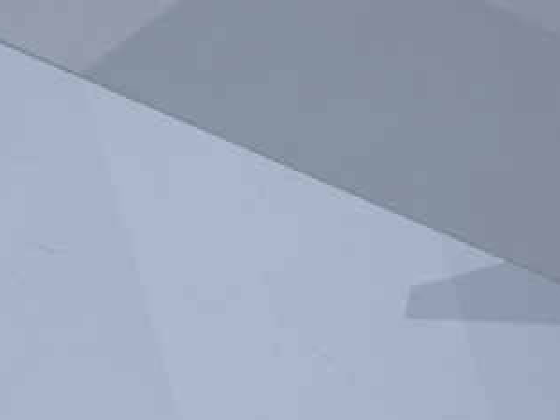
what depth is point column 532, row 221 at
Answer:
102.6 centimeters
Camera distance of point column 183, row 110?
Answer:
97.4 centimeters
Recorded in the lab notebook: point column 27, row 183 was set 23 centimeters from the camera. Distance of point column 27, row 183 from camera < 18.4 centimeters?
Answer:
no
